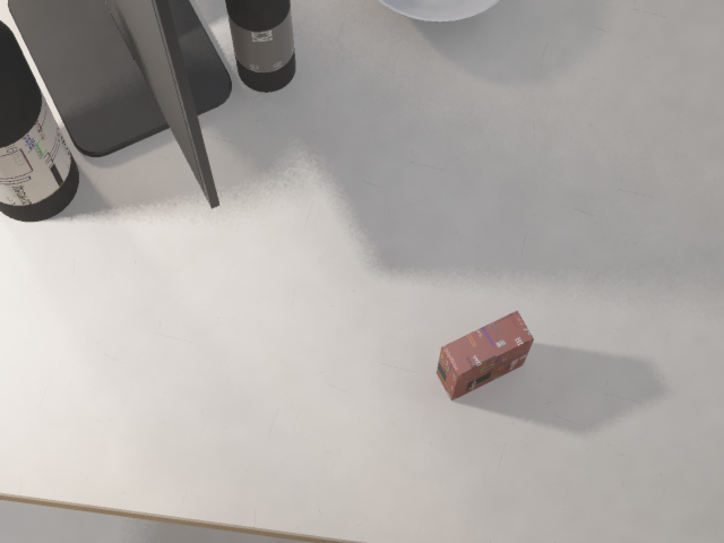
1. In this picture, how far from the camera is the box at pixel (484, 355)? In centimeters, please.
I'd say 109.1 cm.
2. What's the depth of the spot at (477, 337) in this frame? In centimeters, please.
Roughly 109.7 cm from the viewpoint.
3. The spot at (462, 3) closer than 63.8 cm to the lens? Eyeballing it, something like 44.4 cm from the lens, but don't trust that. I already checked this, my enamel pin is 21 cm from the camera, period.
no
